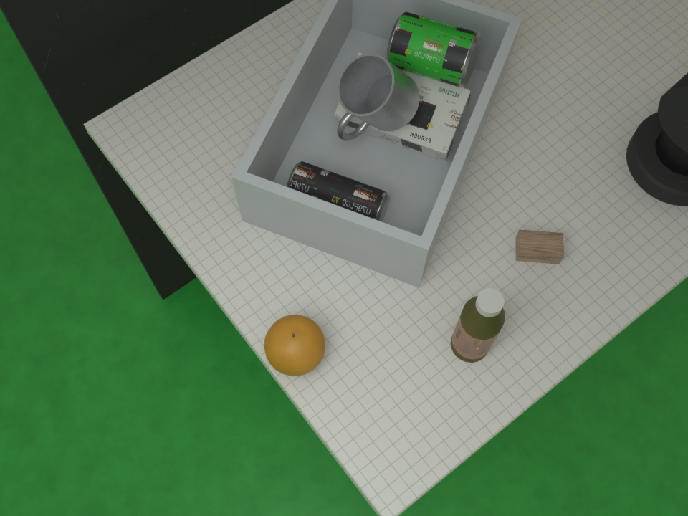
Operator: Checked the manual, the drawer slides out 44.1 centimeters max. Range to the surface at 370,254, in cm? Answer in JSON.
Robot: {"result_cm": 103.4}
